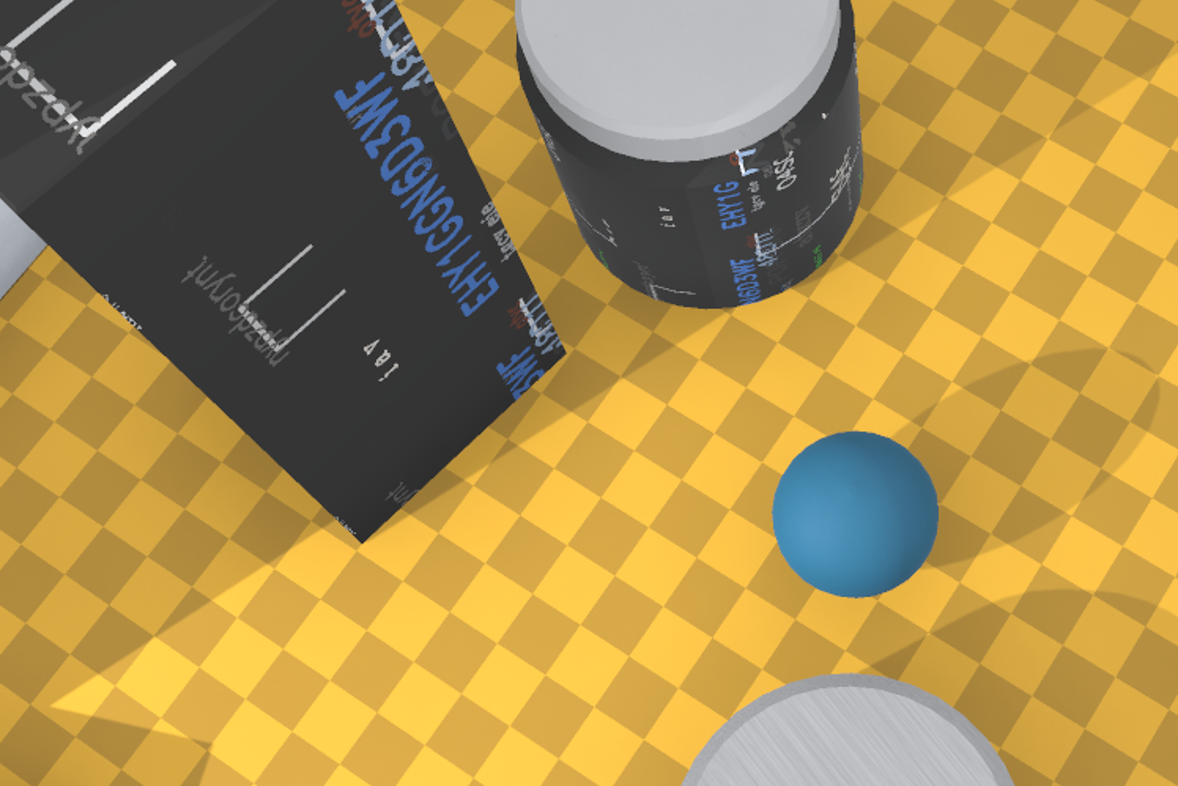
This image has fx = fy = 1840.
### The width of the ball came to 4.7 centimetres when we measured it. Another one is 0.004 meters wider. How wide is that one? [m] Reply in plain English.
That comes to 0.051 meters.

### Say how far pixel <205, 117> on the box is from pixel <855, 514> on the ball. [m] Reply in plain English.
Straight-line distance, pixel <205, 117> on the box to pixel <855, 514> on the ball: 0.214 meters.

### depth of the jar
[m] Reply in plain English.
The range from the camera to the jar is 0.488 meters.

